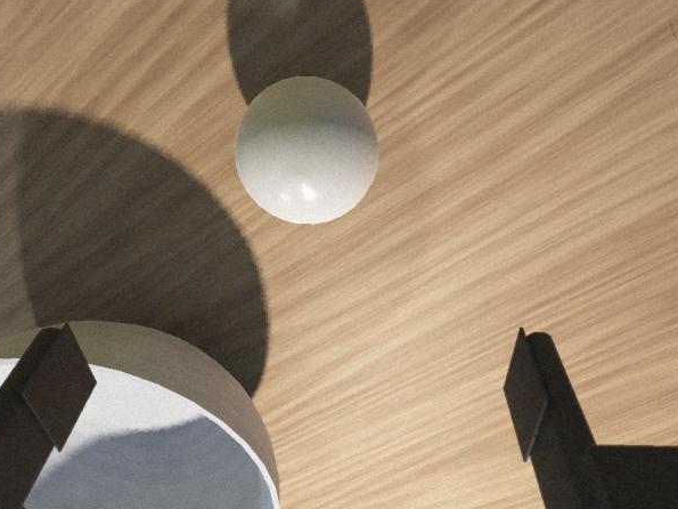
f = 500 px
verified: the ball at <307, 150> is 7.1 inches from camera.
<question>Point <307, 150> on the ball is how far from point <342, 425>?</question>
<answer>About 8.6 inches</answer>
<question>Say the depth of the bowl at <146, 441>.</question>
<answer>About 13.4 inches</answer>
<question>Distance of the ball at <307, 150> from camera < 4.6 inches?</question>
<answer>No</answer>
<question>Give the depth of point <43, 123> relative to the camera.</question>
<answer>About 9.4 inches</answer>
